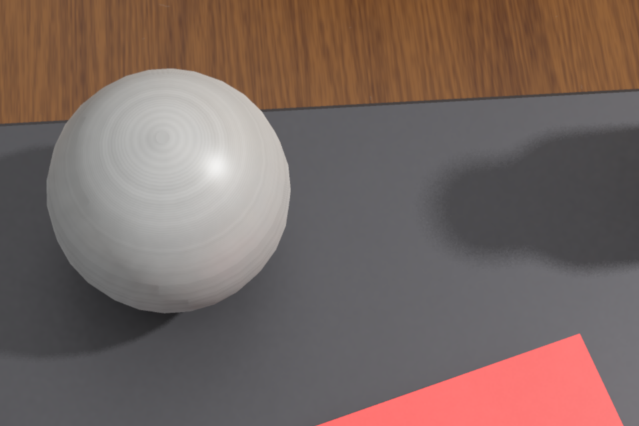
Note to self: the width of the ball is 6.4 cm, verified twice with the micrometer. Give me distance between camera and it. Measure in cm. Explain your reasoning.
Physical span ≈ 6.4 cm (given)
Edge pixels: (49, 173), (287, 208)
Apparent span = √((287 - 49)² + (208 - 173)²) = 241 px
Focal length ≈ 1280 px
Depth = focal length × physical span / apparent span = 1280 × 6.4 / 241 = 34.0 cm
